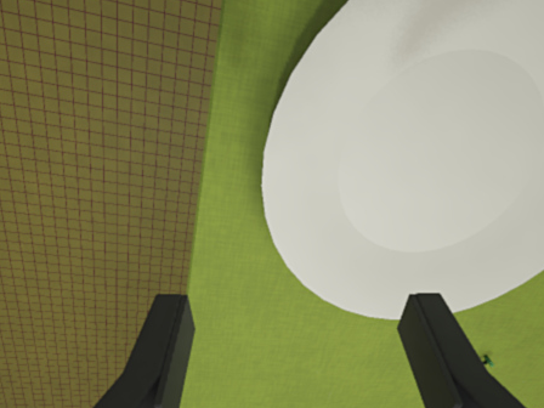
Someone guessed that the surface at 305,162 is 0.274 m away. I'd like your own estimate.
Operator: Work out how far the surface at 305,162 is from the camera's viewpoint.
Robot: 0.224 m
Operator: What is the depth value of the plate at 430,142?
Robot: 0.237 m
